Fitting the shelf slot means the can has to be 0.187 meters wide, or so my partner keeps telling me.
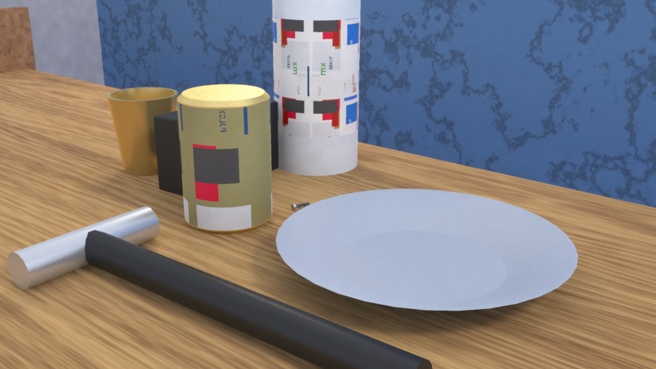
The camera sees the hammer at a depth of 0.424 meters.
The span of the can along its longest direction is 0.123 meters.
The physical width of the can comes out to 0.072 meters.
